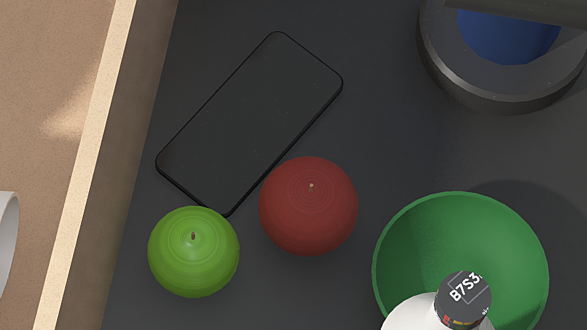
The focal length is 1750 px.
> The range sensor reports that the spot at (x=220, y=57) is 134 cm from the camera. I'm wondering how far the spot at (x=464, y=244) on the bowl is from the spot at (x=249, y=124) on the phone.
18 cm
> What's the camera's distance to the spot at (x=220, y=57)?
134 cm
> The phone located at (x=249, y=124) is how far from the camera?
131 cm
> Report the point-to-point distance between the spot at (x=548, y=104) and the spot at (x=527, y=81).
3 cm
